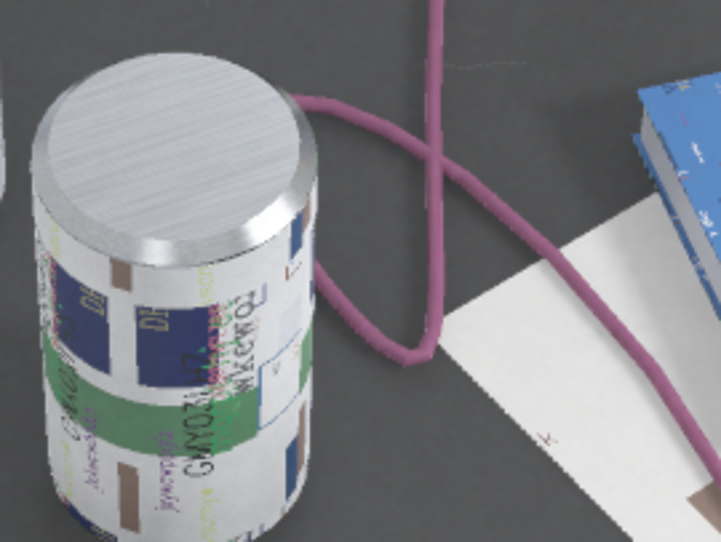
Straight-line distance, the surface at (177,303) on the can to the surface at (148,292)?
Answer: 0.7 cm.
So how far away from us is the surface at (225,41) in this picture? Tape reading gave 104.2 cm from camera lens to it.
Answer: 104.2 cm.
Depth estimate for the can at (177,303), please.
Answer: 84.5 cm.
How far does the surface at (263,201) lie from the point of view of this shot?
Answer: 84.3 cm.
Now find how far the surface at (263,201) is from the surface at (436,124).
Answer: 18.1 cm.
